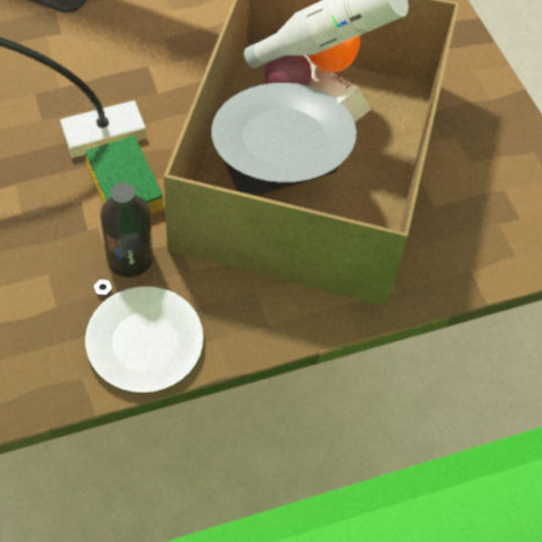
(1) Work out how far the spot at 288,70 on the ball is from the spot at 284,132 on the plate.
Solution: around 10 cm
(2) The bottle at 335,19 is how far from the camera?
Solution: around 130 cm
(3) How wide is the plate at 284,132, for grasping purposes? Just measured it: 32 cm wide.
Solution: 32 cm
